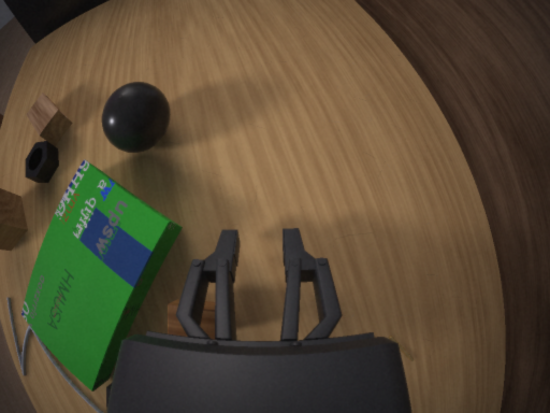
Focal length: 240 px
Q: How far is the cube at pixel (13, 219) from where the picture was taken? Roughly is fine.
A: 5 inches
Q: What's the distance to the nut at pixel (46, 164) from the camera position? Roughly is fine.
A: 6 inches
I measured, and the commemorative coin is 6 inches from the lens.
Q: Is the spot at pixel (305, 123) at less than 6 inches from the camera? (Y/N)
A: N
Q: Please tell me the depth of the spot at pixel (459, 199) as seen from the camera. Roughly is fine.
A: 8 inches
